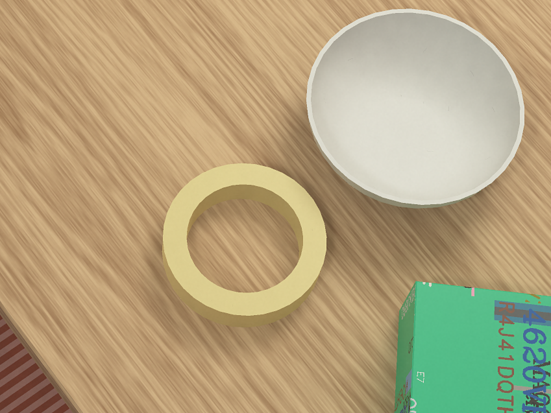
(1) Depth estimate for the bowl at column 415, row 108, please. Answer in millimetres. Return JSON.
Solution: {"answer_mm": 957}
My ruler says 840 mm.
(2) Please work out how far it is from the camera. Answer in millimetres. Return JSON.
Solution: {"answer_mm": 840}
